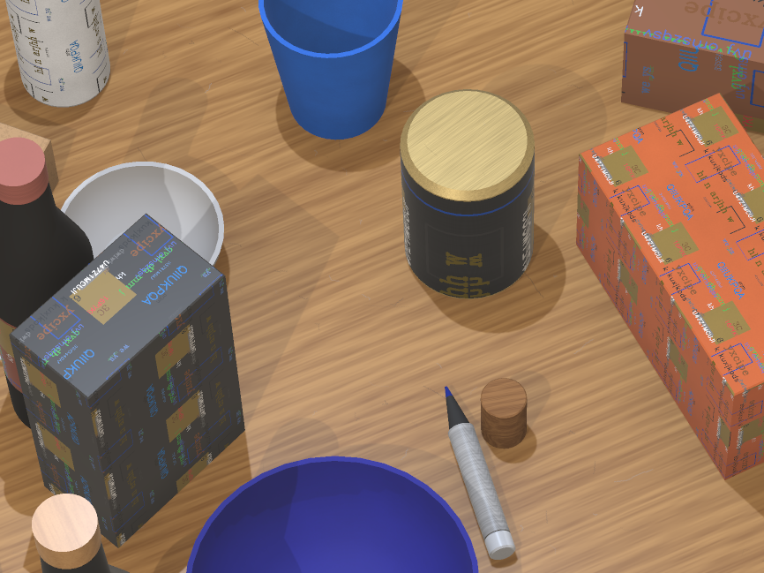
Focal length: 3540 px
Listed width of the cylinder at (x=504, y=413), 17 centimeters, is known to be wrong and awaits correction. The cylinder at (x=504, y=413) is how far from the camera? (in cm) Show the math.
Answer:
True span ≈ 2.5 cm
Opposite edges: (481, 413), (526, 413)
Span in the image = 526 − 481 = 45 px
Depth = focal length × true span / span in the image = 3540 × 2.5 / 45 = 196.7 cm
